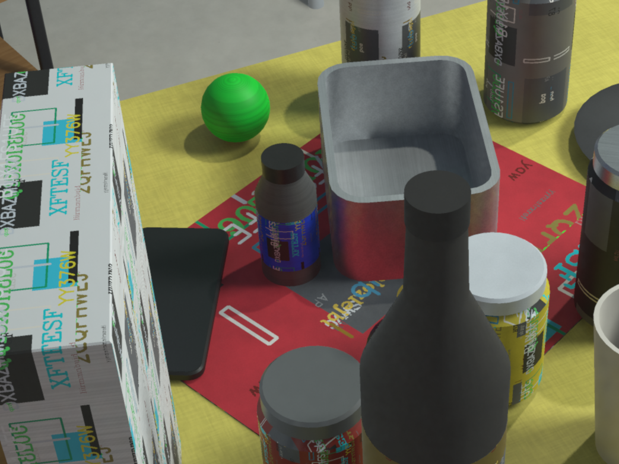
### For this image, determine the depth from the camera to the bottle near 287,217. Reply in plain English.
Depth: 37.5 in.

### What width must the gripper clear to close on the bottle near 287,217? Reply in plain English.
My estimate is 1.7 in.

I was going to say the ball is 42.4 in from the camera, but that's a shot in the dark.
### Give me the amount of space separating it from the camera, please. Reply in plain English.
Roughly 42.9 in from the viewpoint.

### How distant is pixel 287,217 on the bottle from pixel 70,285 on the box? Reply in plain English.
15.4 in

